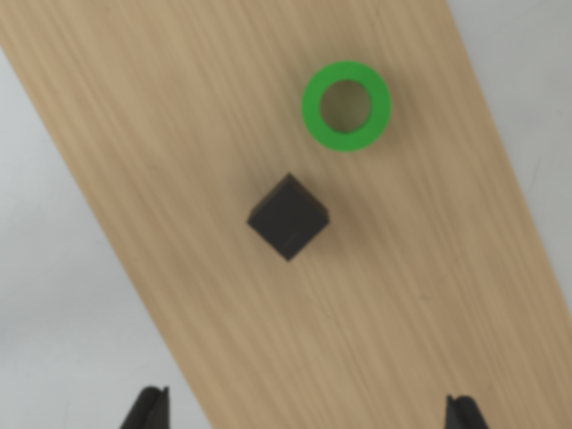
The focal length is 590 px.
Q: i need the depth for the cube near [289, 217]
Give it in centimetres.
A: about 34.6 cm
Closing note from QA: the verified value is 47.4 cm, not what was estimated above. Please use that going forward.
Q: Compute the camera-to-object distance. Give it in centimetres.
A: 47.4 cm
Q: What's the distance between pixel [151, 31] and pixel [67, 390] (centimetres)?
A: about 34.5 cm
